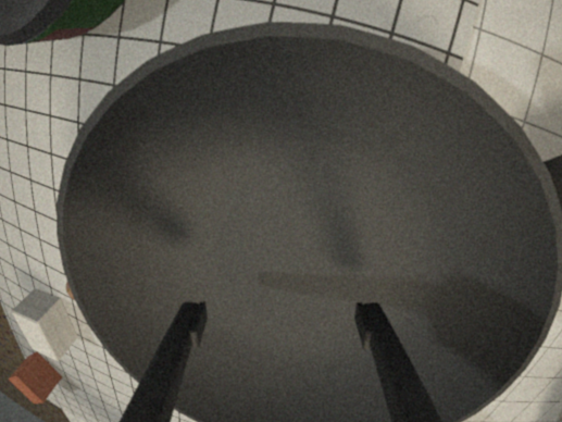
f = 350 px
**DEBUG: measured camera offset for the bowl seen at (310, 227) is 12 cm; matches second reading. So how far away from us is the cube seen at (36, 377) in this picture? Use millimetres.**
218 mm

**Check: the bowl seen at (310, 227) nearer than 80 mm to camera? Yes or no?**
no

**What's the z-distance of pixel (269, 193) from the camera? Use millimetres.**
117 mm

